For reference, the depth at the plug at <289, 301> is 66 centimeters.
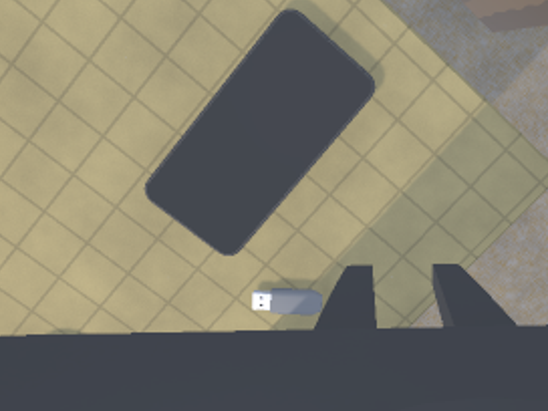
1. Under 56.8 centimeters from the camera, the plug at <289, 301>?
no
